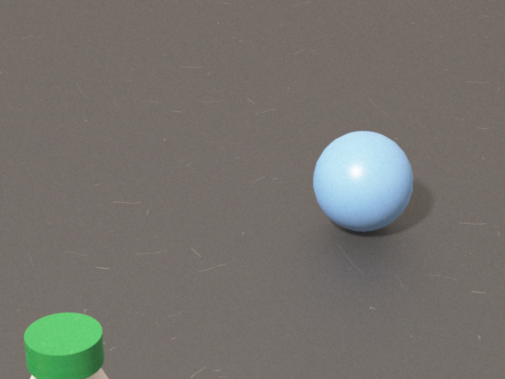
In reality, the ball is 6.5 centimetres wide.
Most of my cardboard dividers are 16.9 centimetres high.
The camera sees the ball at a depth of 94.2 centimetres.
